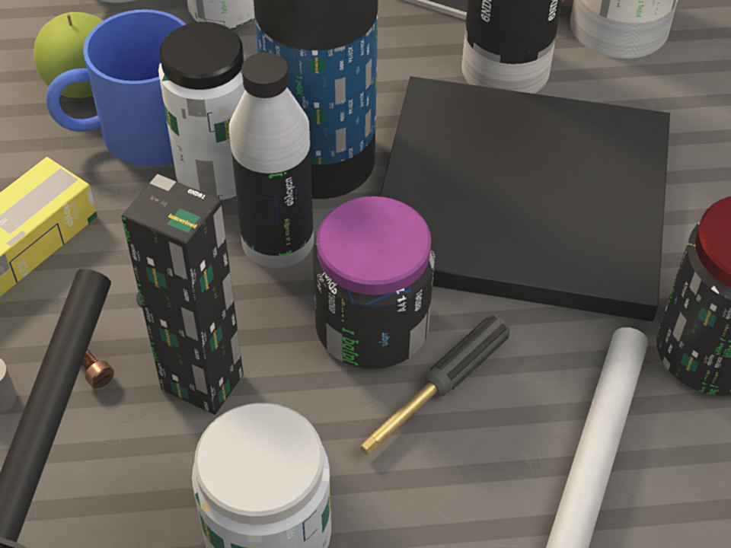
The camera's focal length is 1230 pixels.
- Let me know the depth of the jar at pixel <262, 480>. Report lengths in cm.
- 70.4 centimeters.
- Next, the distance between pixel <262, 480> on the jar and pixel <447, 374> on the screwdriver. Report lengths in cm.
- 19 centimeters.
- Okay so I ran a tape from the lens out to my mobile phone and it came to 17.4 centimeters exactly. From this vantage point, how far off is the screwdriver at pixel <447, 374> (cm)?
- 84.6 centimeters.
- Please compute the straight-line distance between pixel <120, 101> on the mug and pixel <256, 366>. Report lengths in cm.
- 23.4 centimeters.
